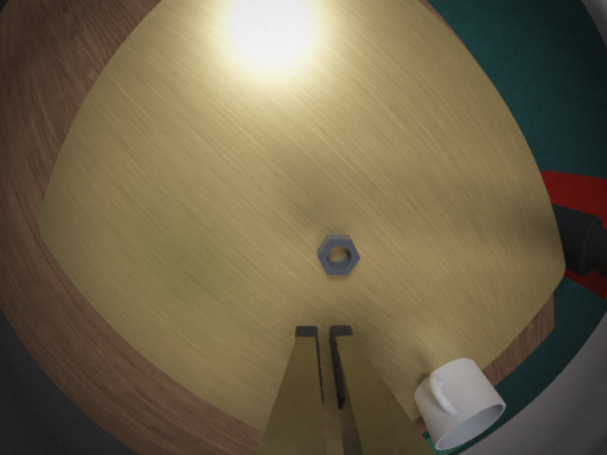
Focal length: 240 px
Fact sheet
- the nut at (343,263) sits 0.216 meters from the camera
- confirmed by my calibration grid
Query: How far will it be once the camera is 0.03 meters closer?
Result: 0.186 meters
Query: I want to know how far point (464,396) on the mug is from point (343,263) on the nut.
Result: 0.244 meters
